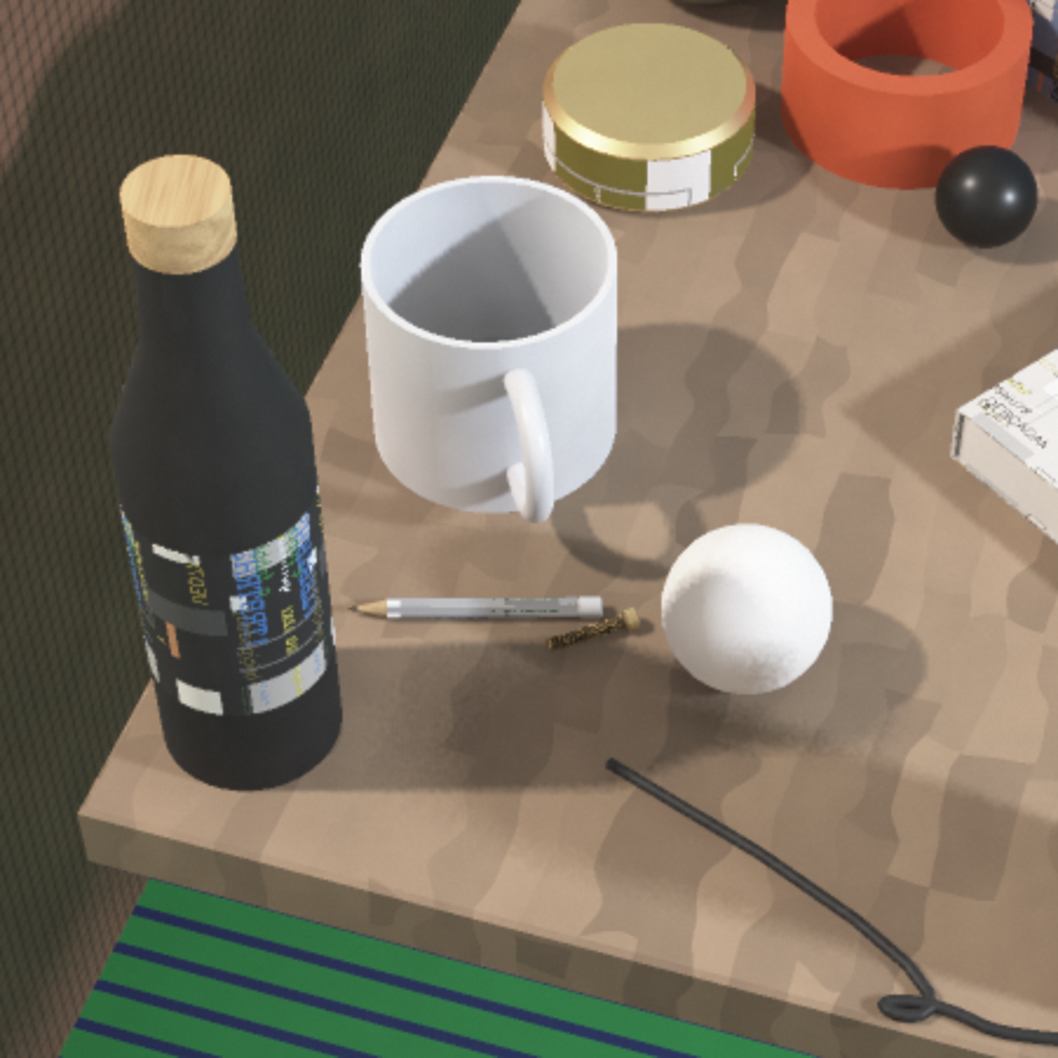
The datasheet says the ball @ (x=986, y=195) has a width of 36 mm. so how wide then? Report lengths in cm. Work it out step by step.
True size = 3.6 cm (given)
There's nothing to calculate: the width is 3.6 cm.
